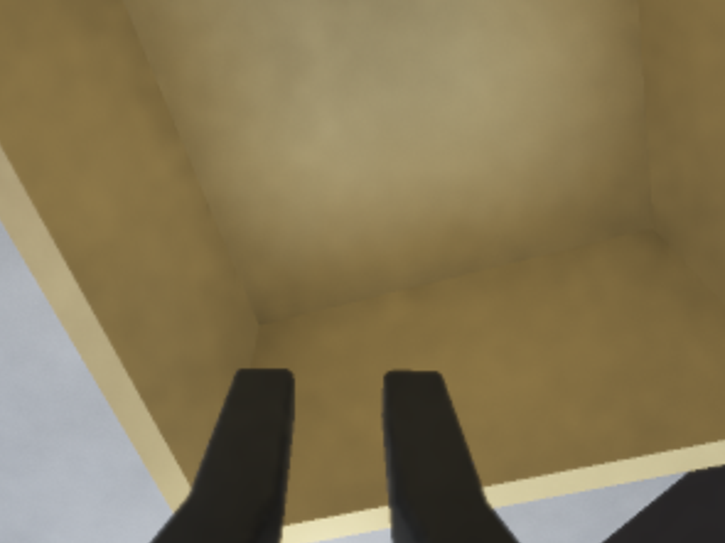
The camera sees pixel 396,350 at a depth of 19.4cm.
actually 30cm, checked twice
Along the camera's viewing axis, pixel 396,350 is 30cm out.
